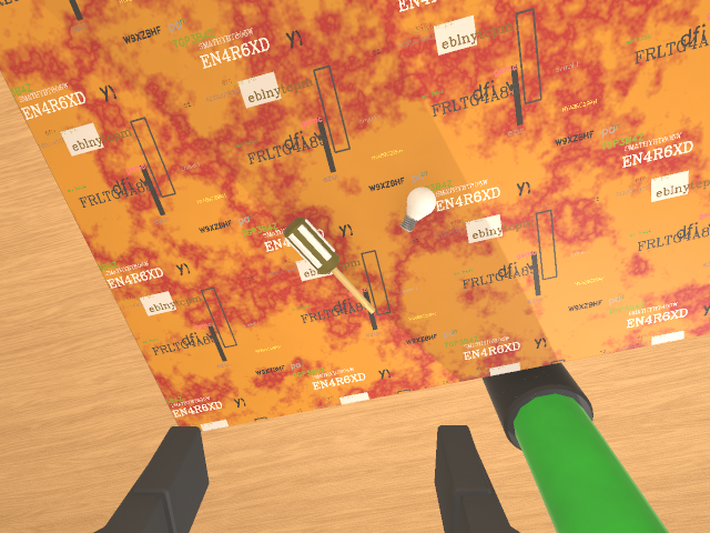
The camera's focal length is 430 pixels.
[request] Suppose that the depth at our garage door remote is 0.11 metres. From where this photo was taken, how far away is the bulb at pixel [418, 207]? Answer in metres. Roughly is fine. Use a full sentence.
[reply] The camera is separated from the bulb at pixel [418, 207] by 0.35 metres.
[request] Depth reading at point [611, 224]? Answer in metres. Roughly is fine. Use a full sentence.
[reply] Relative to the camera, point [611, 224] sits at a depth of 0.38 metres.
